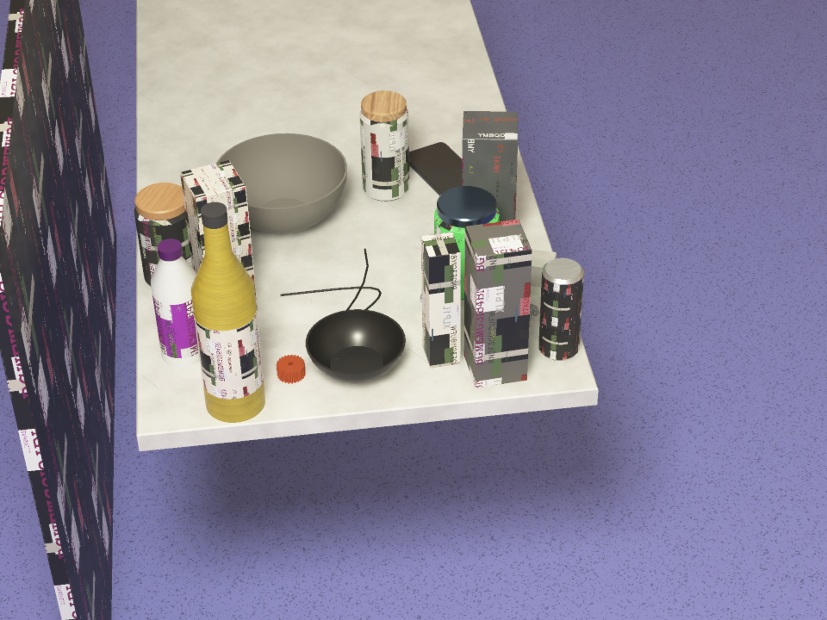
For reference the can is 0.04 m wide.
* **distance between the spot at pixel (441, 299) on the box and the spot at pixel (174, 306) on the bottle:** 0.26 m
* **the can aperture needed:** 0.04 m
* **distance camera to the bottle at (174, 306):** 1.61 m
